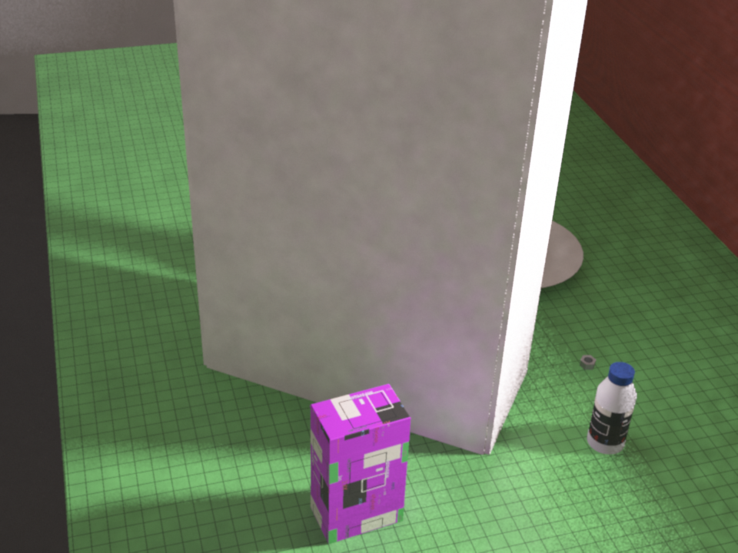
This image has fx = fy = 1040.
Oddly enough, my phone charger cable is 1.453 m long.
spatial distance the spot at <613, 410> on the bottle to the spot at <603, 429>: 0.036 m
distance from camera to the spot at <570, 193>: 1.808 m
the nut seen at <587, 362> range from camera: 1.43 m
